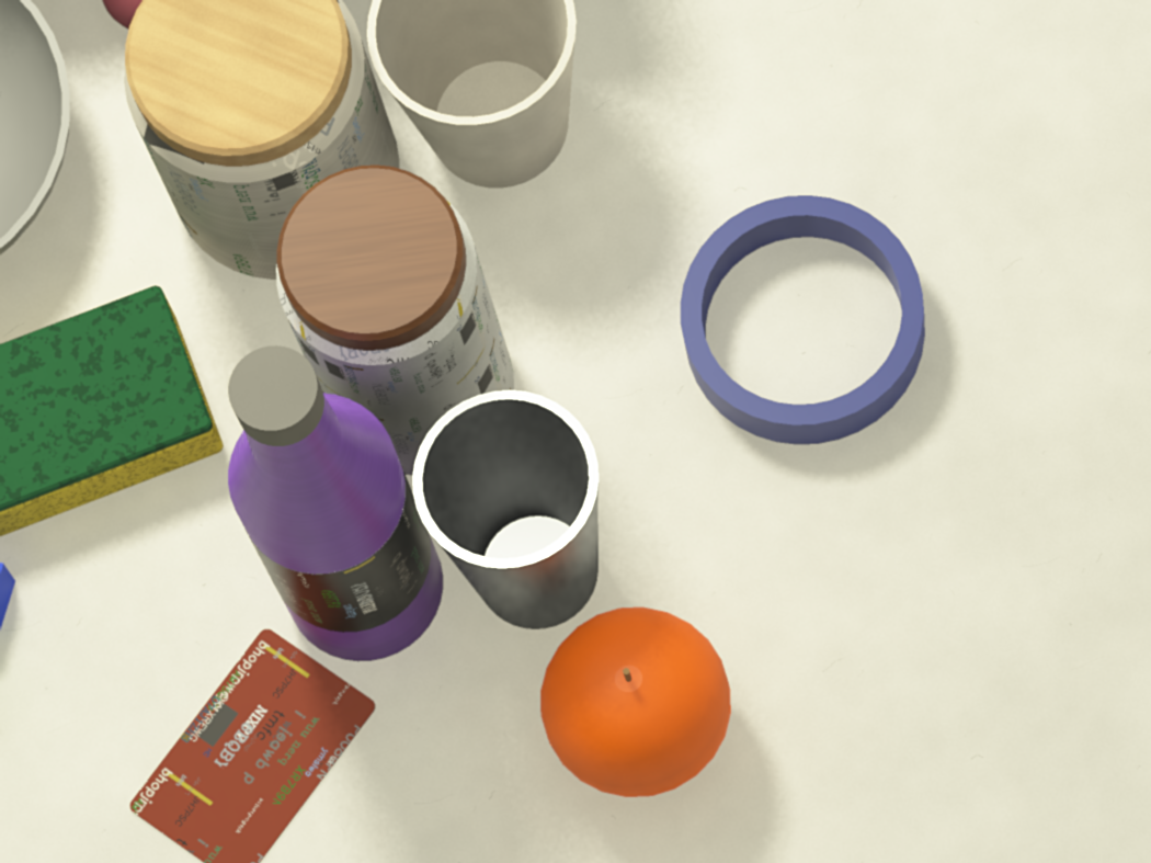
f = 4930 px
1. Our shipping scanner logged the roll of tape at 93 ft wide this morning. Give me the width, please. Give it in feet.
That 93 ft doesn't fit this picture. I'd estimate 0.3 ft.
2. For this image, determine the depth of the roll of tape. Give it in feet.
6.2 ft
